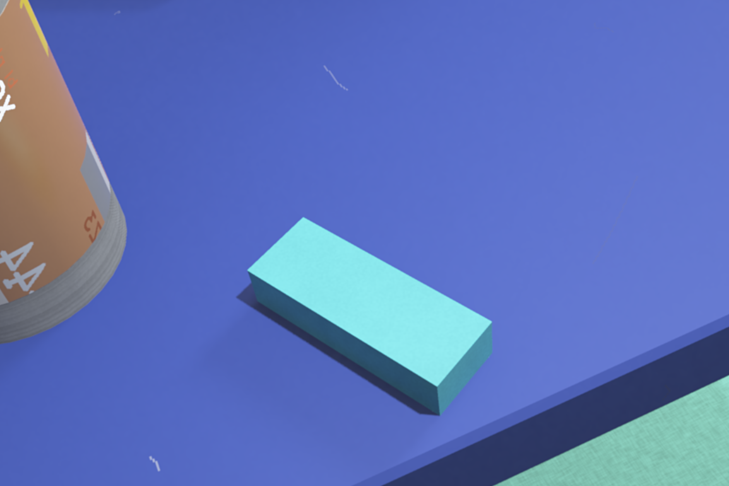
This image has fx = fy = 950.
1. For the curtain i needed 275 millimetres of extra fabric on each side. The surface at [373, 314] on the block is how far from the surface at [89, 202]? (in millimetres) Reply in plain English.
Around 79 millimetres, point to point.
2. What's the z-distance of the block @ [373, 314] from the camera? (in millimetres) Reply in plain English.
226 millimetres from the camera.
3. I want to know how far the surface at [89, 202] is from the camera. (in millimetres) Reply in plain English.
Depth: 244 millimetres.
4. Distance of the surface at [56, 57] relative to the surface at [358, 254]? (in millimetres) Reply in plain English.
153 millimetres or so.
